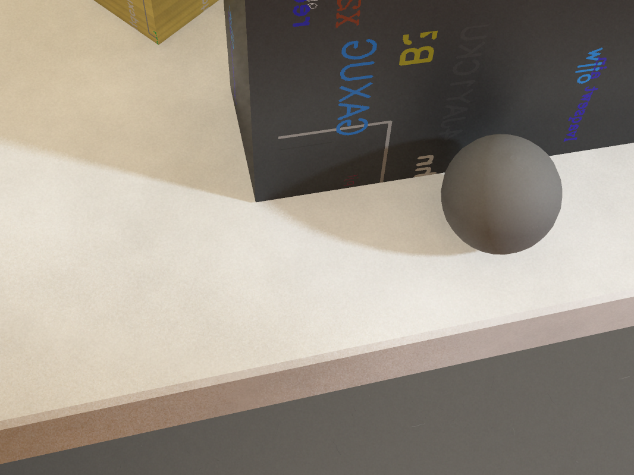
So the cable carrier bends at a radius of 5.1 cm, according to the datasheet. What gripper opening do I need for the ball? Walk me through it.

Distance from the camera ≈ 29.4 cm
Edge pixels: (441, 194), (561, 194)
Span in the image = 561 - 441 = 120 px
Focal length ≈ 920 px
Physical span = distance from the camera × span in the image / focal length = 29.4 × 120 / 920 = 3.8 cm
